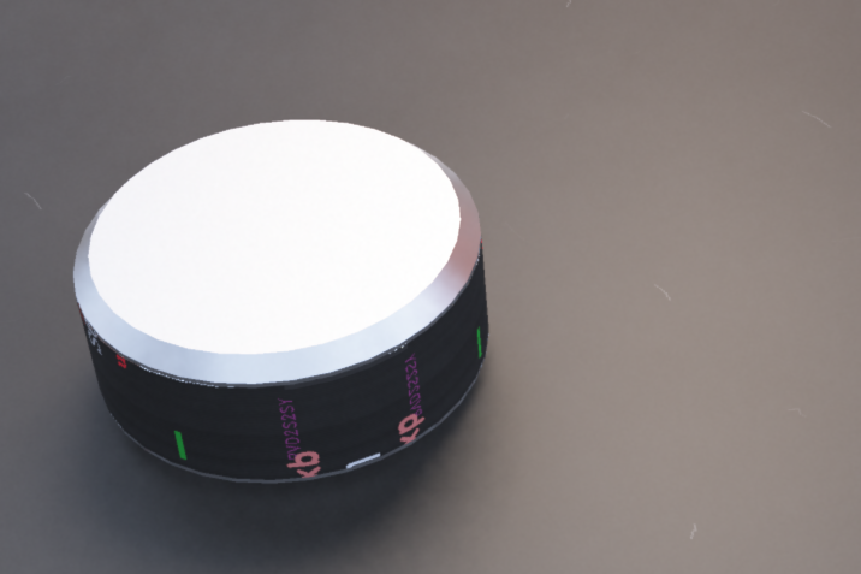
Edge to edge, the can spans 8.1 cm.
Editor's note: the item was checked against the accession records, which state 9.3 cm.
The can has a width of 9.3 cm.
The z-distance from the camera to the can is 40.9 cm.
